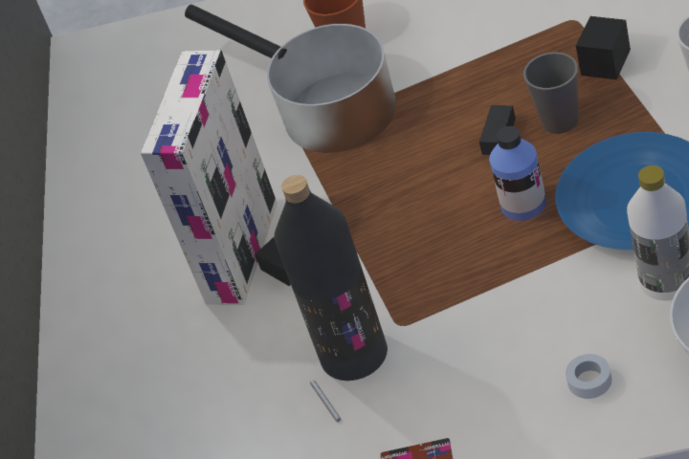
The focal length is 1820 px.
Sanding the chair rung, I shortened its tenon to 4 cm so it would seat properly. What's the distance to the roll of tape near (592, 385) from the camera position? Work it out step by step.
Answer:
Real size ≈ 5.4 cm
Endpoints: (566, 376), (611, 376)
Apparent size = 611 − 566 = 45 px
Depth = focal length × real size / apparent size = 1820 × 5.4 / 45 = 218.4 cm
